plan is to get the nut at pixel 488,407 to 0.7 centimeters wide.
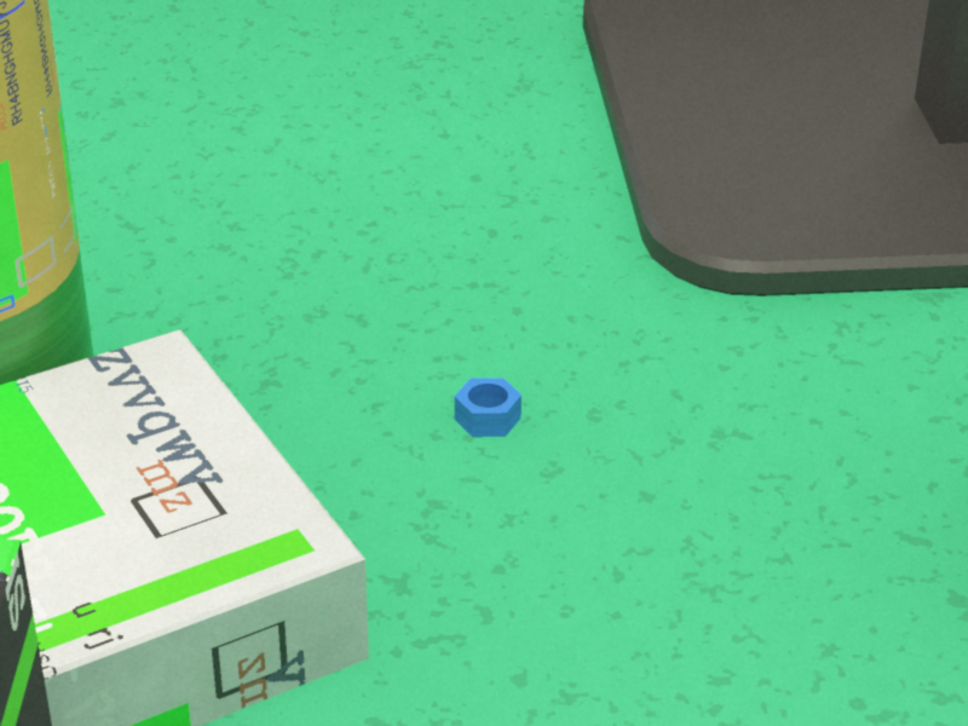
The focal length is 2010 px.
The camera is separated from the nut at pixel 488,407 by 44.8 centimeters.
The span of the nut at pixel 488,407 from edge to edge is 1.4 centimeters.
